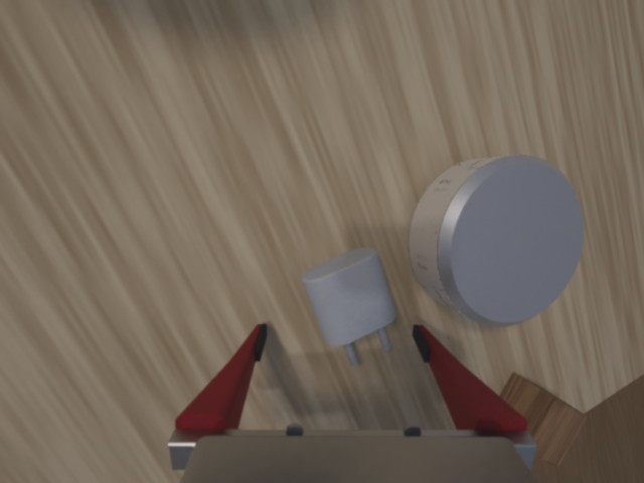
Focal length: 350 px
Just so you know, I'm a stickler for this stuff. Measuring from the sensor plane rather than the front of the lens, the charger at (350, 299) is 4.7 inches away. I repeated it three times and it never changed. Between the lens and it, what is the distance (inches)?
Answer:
4.7 inches
